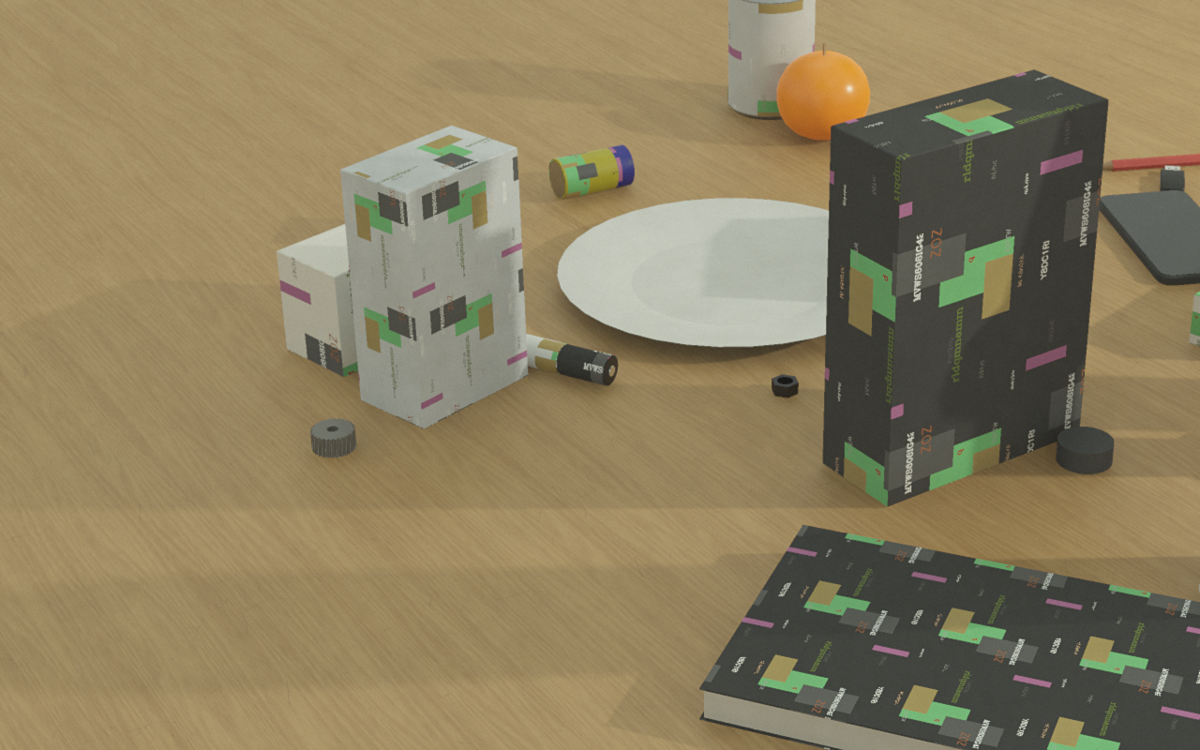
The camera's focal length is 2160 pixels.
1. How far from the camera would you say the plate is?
Approx. 1.59 m.
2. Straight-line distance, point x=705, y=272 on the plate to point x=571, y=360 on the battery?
Approx. 0.19 m.
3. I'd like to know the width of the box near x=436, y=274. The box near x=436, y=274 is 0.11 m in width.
0.11 m.
